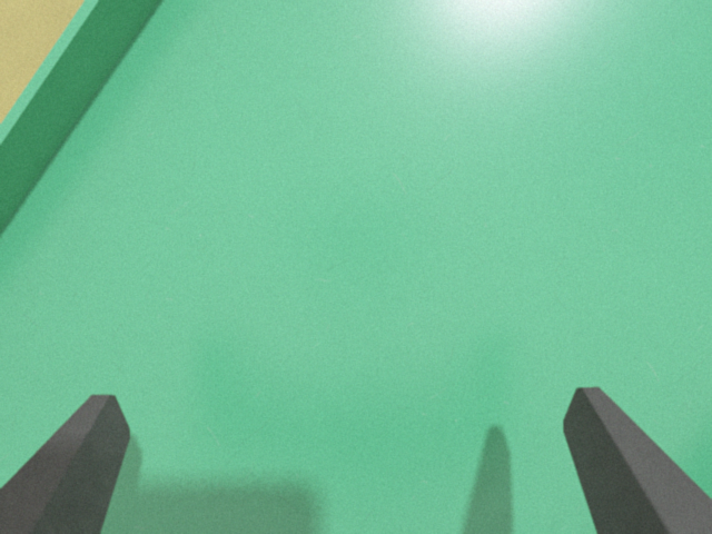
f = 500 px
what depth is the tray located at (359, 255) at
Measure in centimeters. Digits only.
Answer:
12.5
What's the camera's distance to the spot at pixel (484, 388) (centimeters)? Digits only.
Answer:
12.7
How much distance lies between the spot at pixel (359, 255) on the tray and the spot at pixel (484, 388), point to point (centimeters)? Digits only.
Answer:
4.6
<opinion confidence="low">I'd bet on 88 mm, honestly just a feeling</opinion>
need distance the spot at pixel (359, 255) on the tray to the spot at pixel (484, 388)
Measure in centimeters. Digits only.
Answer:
4.6
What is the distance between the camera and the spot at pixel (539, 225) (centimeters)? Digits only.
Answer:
12.4
